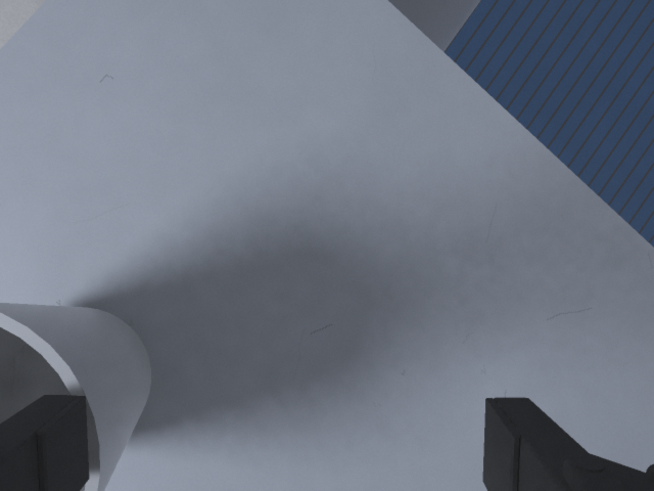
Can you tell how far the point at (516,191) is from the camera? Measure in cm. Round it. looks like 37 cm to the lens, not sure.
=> Roughly 23 cm.
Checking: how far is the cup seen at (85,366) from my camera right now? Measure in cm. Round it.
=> Roughly 15 cm.
